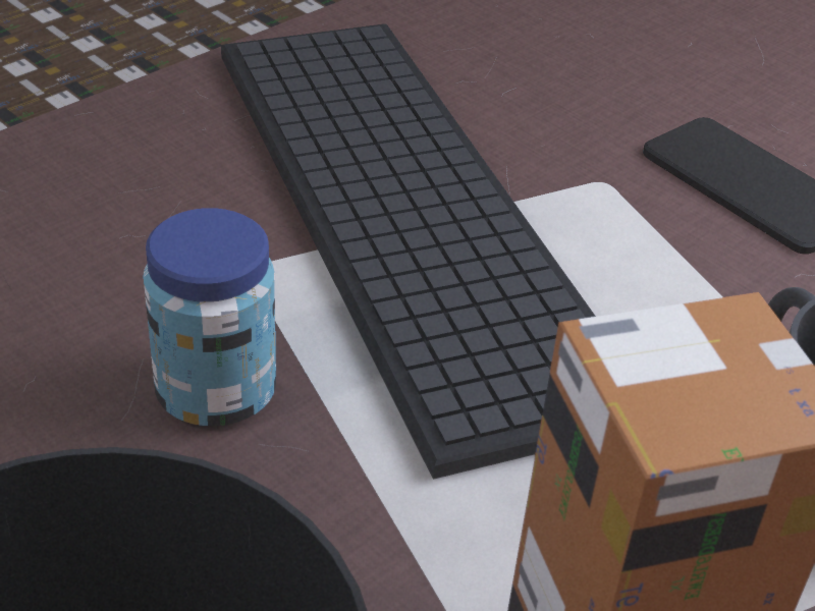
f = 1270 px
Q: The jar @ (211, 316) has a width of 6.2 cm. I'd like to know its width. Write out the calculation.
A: Actual size = 6.2 cm (as stated)
No estimate is needed, so the answer is 6.2 cm.
